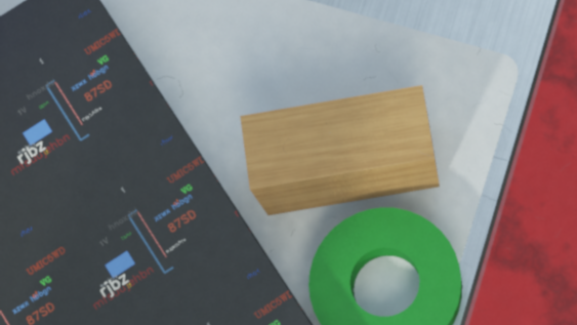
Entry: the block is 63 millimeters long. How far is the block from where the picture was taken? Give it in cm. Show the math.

Actual span ≈ 6.3 cm (given)
Edges: (247, 166), (431, 135)
Span in pixels = sqrt((431 - 247)^2 + (166 - 135)^2) = 187 px
Focal length ≈ 1470 px
Distance from the camera = focal length * actual span / span in pixels = 1470 * 6.3 / 187 = 49.5 cm
